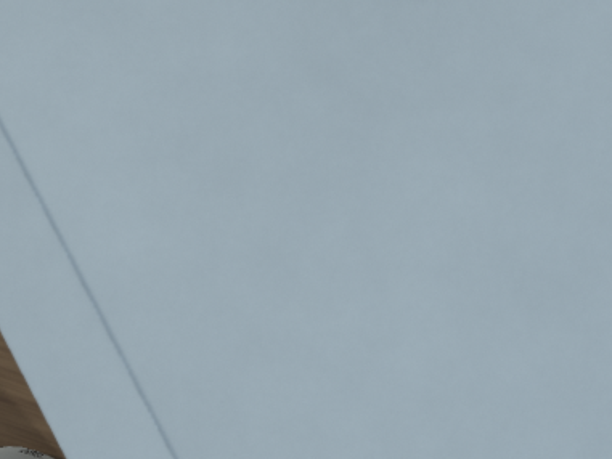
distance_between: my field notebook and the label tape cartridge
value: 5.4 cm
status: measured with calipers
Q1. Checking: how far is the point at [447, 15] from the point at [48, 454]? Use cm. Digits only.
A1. 47.2

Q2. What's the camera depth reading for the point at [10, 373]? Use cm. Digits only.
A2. 67.9

